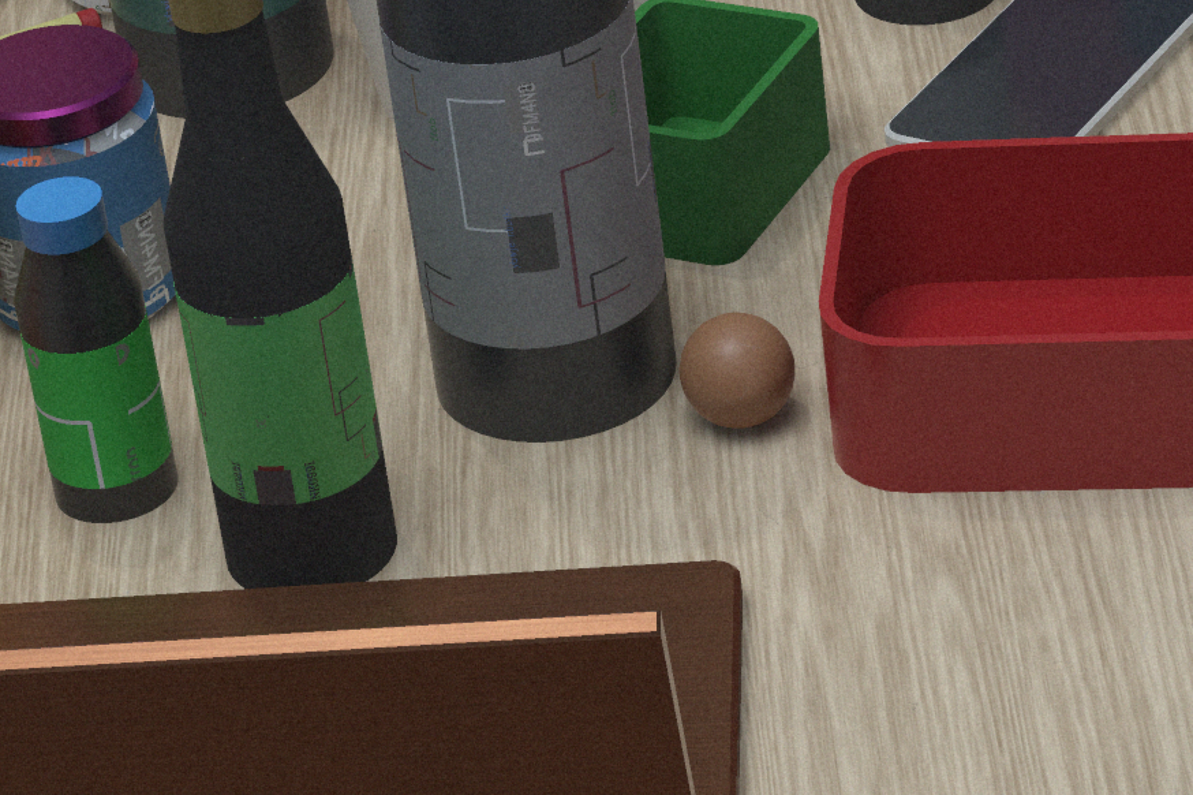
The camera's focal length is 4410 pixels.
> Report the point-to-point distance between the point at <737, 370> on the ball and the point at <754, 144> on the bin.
~0.14 meters
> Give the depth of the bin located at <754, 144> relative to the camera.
~1.65 meters
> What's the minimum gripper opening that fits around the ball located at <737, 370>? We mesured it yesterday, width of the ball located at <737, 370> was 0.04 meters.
0.04 meters
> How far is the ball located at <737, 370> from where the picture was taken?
~1.54 meters
